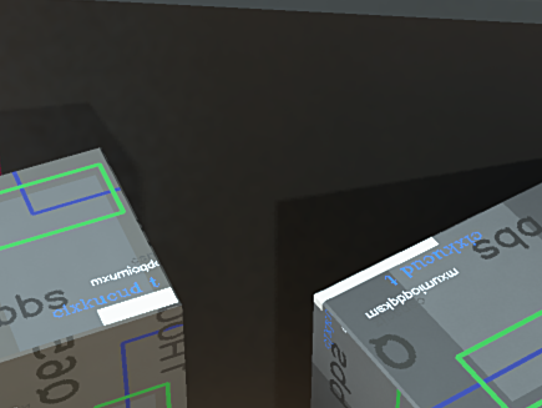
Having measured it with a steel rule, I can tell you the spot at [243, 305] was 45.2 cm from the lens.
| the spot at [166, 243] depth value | 43.8 cm |
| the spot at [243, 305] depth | 45.2 cm |
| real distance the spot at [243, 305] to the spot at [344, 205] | 4.8 cm |
